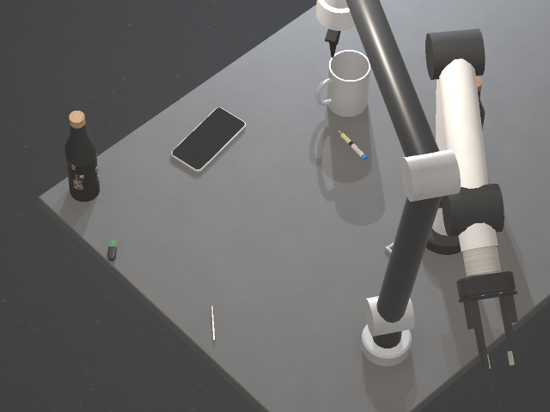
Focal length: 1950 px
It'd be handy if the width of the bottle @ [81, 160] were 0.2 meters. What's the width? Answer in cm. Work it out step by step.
Distance ≈ 376.5 cm
Opposite edges: (65, 157), (95, 154)
Apparent size = √((95 - 65)² + (157 - 154)²) = 30 px
Actual size = distance × apparent size / focal length = 376.5 × 30 / 1950 = 5.8 cm
